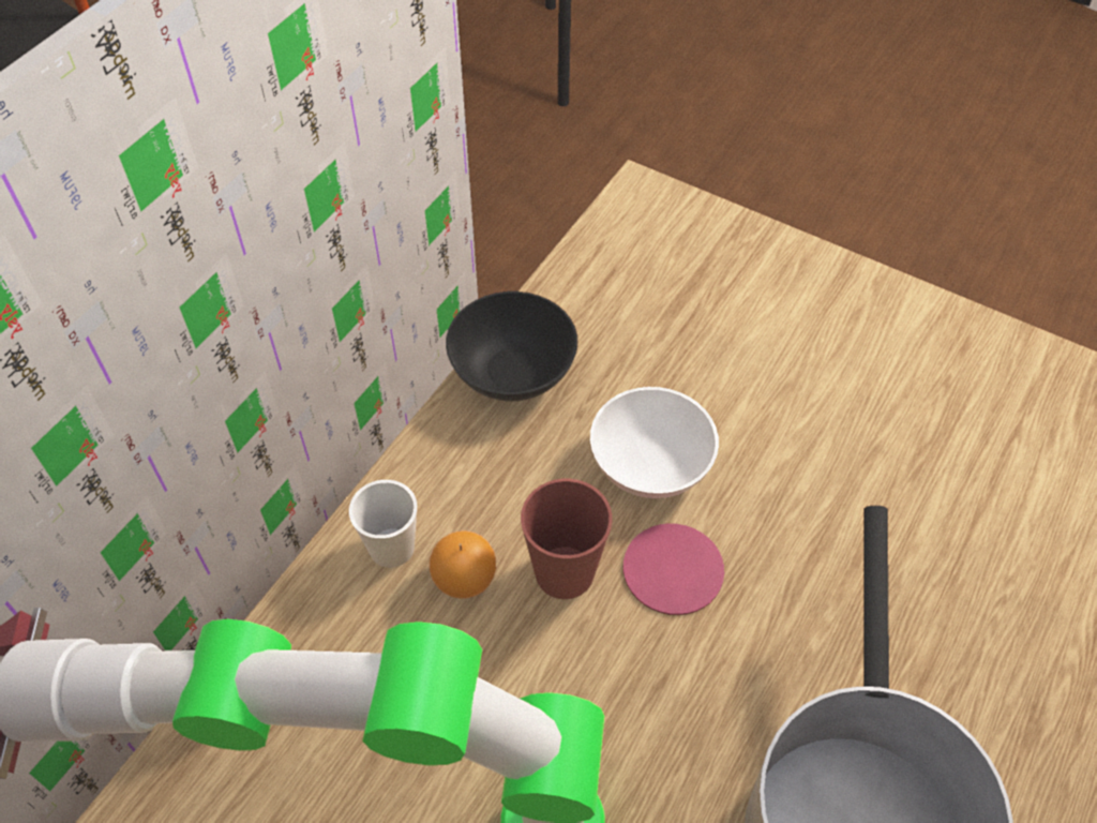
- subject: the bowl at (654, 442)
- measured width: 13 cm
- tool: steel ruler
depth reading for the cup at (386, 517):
117.4 cm
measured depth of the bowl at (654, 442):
125.4 cm
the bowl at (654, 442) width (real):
13 cm
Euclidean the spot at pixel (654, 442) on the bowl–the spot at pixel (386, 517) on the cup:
30.4 cm
